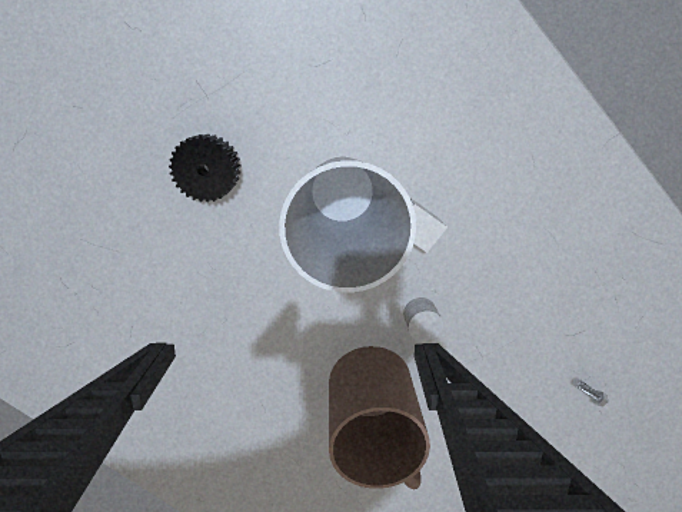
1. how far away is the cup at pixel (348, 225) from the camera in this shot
34.2 centimetres
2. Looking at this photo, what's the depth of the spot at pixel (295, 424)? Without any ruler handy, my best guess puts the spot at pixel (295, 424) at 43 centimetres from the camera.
42.1 centimetres
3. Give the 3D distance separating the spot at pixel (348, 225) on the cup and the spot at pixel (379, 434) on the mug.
19.1 centimetres
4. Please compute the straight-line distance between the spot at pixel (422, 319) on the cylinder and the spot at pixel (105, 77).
29.9 centimetres
